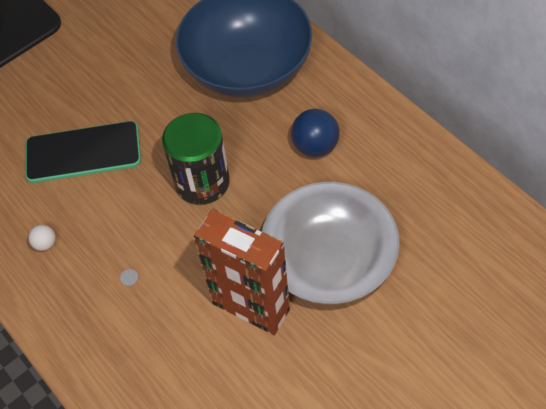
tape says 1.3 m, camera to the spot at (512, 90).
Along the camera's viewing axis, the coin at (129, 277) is 1.025 m out.
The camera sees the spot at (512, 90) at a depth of 1.3 m.
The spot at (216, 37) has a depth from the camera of 1.206 m.
